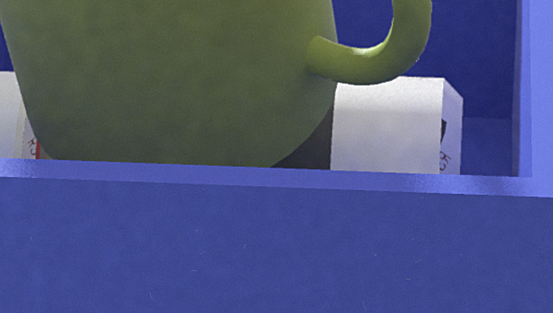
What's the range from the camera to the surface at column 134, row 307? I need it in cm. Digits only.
61.4
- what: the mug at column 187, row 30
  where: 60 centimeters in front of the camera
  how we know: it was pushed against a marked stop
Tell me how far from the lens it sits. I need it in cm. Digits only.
60
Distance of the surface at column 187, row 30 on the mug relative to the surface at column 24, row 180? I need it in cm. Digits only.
6.5
